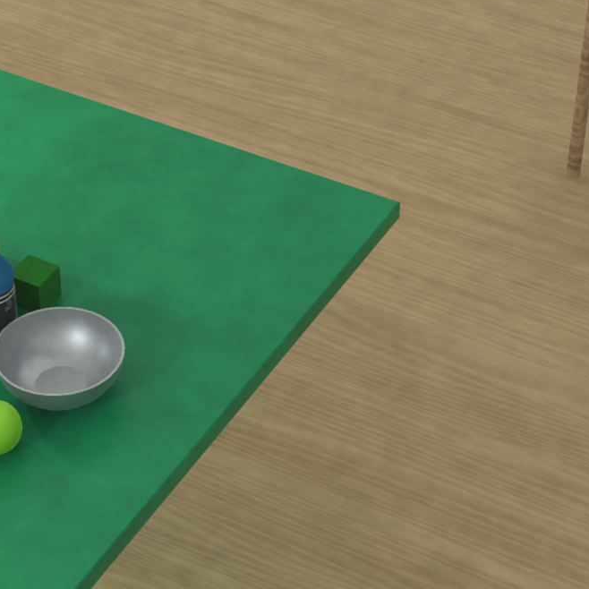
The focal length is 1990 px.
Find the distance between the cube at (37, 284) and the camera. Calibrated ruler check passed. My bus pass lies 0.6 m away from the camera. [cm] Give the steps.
Actual span ~ 6.1 cm
Opposite edges: (14, 284), (60, 280)
Apparent span = sqrt((60 - 14)**2 + (284 - 280)**2) = 46 px
Depth = focal length * actual span / apparent span = 1990 * 6.1 / 46 = 263.9 cm
